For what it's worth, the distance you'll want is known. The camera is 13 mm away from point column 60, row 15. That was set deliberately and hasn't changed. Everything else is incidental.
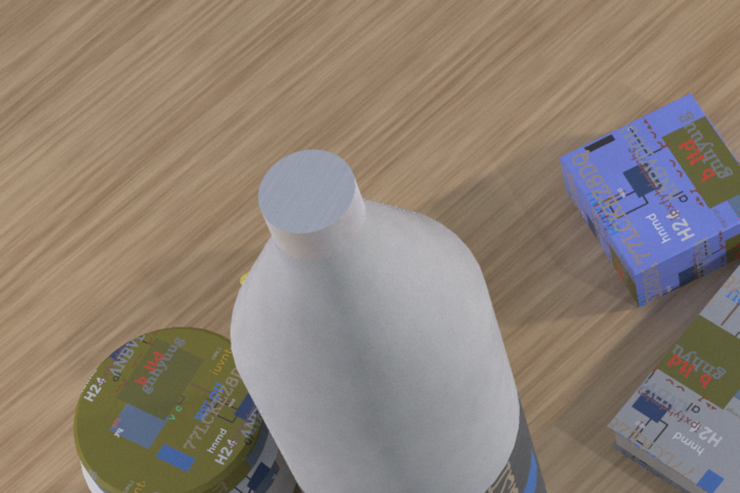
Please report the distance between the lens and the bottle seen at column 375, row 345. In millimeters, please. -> 640 mm.
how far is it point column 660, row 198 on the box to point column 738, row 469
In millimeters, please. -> 134 mm.
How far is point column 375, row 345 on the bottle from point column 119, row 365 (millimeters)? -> 200 mm.
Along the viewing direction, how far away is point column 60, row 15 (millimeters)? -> Roughly 1084 mm. The 13 mm figure must have the wrong number or unit.
